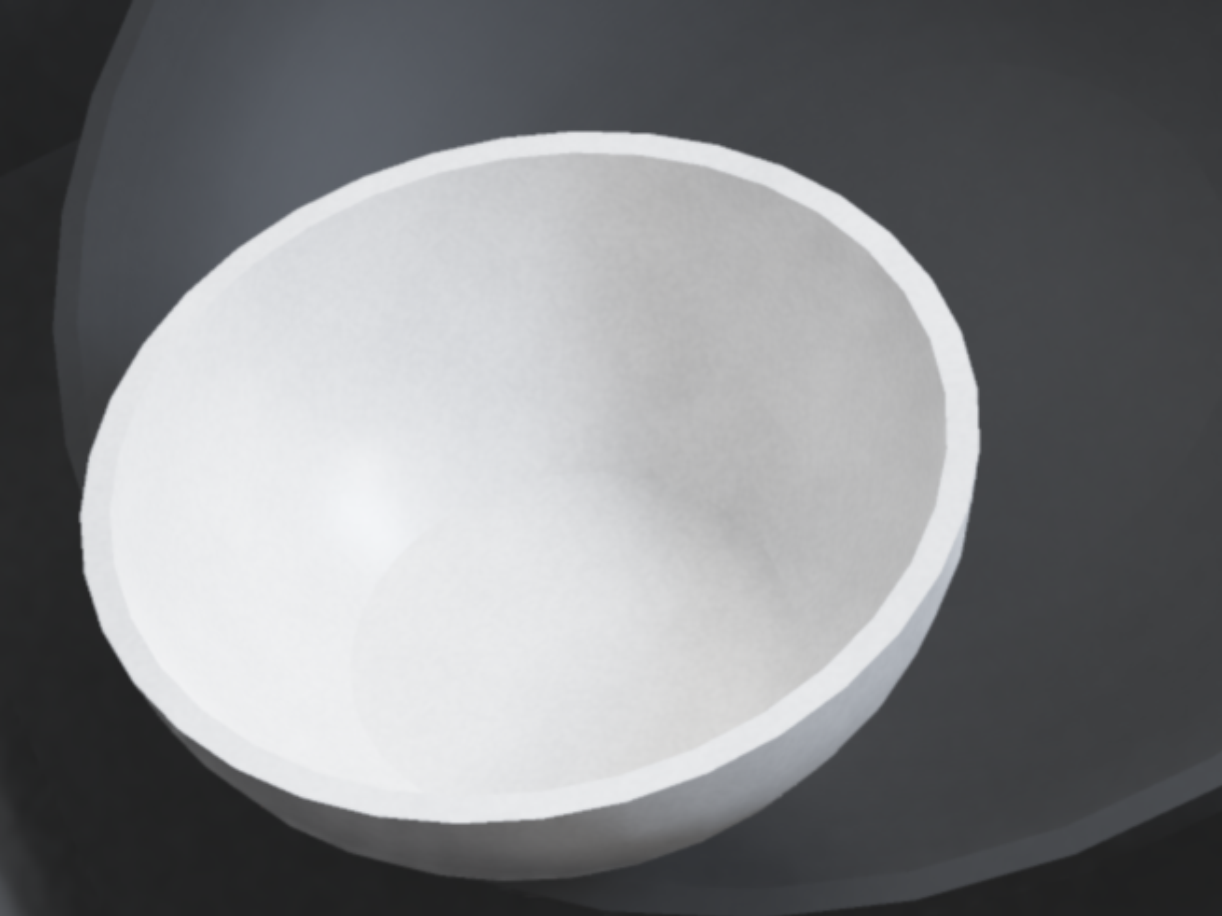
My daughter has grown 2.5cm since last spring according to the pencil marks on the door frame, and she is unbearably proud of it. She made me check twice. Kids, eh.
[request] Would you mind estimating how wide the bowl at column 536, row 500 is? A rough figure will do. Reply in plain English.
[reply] About 9cm across.
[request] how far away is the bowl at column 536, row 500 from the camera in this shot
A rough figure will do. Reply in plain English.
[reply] 42cm or so.
